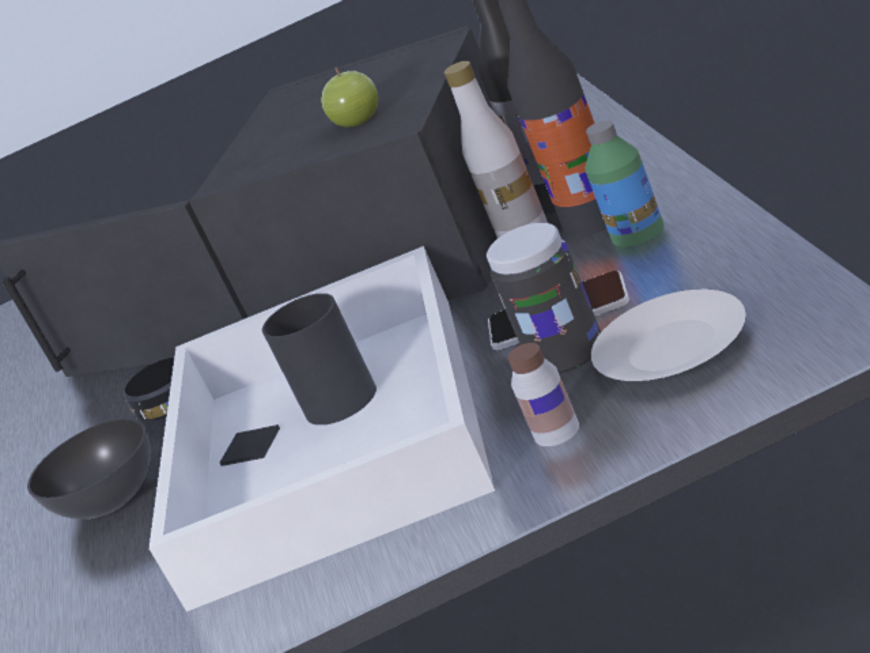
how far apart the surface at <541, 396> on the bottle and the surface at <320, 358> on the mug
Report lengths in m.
About 0.28 meters
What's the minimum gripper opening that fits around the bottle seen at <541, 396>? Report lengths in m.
About 0.04 meters
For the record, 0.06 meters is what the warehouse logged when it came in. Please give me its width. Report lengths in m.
0.06 meters
